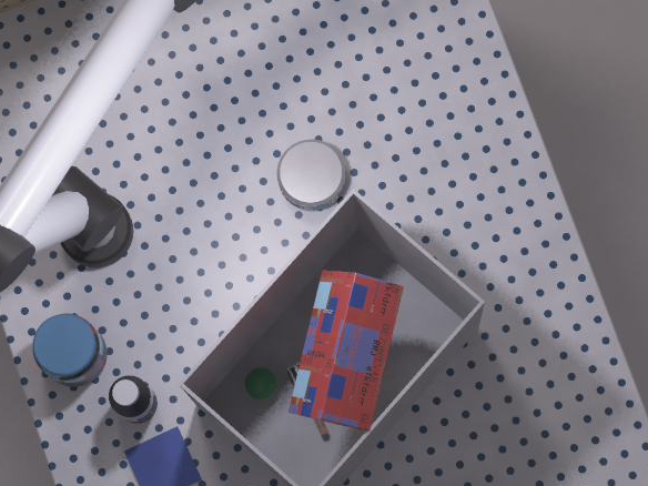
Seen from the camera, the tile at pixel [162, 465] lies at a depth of 268 centimeters.
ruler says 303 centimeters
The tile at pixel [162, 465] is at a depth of 303 centimeters.
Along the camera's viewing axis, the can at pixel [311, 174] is 306 centimeters out.
